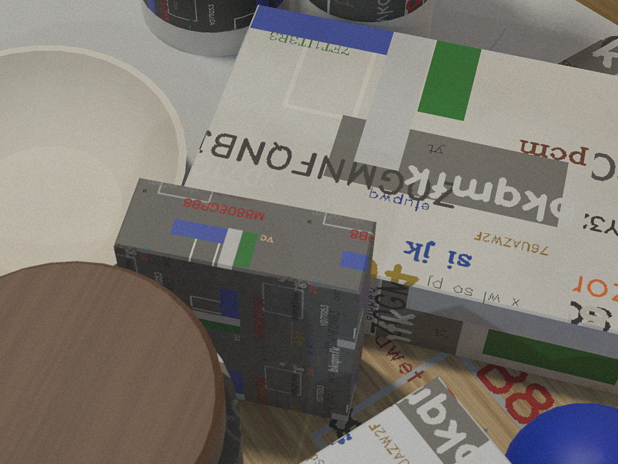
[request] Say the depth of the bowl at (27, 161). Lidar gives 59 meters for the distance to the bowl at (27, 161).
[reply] 59 meters can't be right. It looks like about 0.481 meters.
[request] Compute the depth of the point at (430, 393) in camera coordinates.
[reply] 0.345 meters
